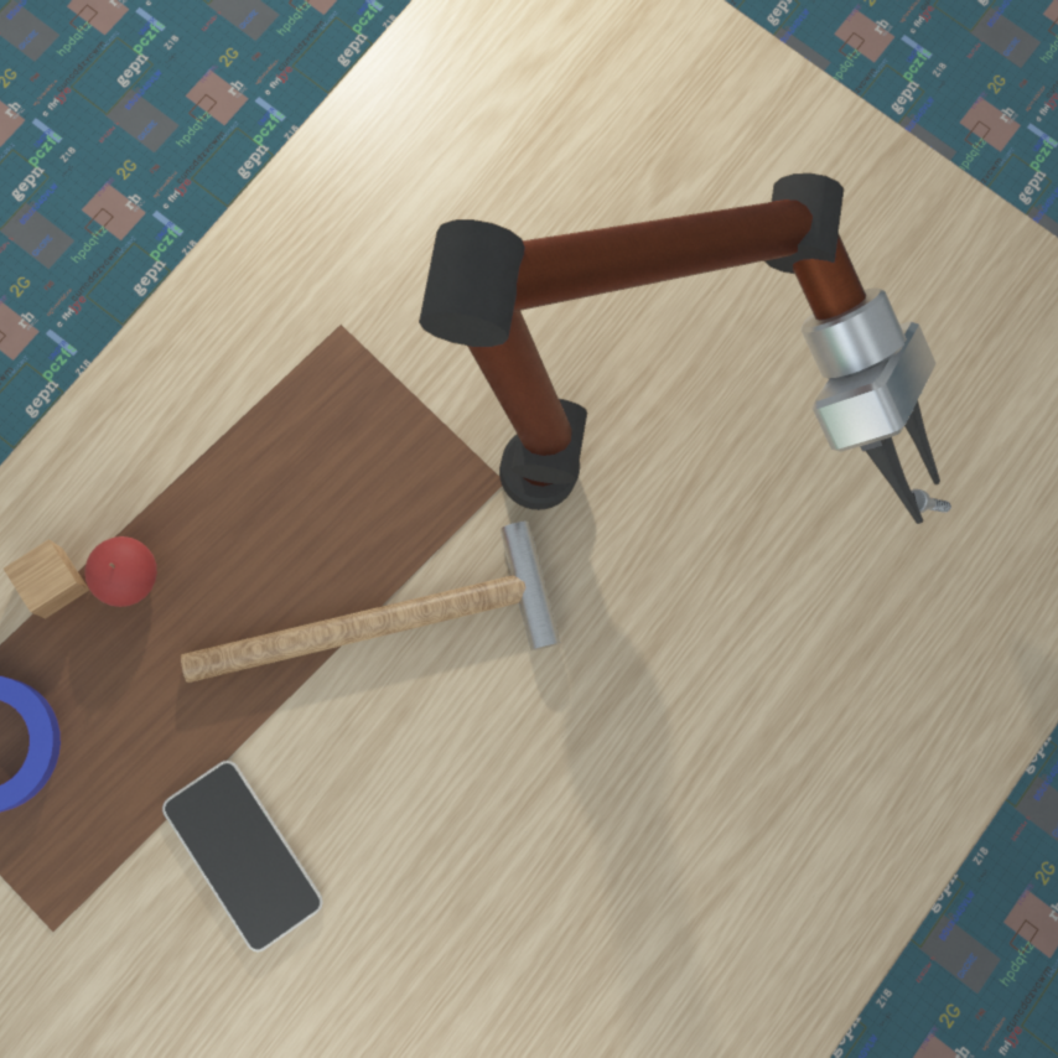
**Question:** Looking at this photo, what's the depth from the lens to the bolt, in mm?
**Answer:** Around 1029 millimetres.

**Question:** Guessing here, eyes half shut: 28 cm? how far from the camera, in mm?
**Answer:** Around 1029 millimetres.

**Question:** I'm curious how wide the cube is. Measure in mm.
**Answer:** Around 49 millimetres.

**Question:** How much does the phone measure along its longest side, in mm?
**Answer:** Around 148 millimetres.

